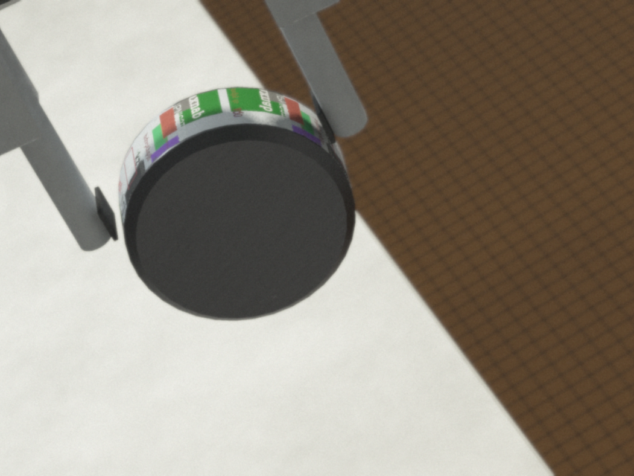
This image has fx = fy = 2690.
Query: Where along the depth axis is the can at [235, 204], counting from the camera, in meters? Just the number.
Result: 0.967
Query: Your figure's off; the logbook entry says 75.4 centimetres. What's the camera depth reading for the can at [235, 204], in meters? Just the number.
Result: 0.754
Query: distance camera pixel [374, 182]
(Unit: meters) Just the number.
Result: 2.483
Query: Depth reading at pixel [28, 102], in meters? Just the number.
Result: 0.734
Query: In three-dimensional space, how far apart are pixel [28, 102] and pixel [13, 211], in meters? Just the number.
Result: 0.516
